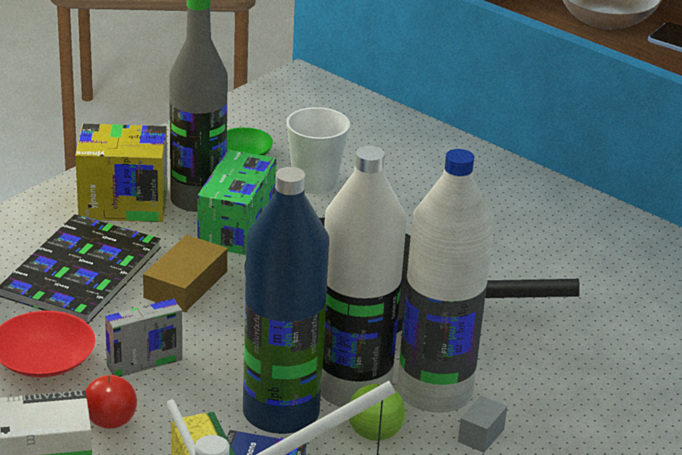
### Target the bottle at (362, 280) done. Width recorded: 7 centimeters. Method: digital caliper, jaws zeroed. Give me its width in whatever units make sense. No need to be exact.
7 centimeters

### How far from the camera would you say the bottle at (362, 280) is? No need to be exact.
approximately 158 centimeters

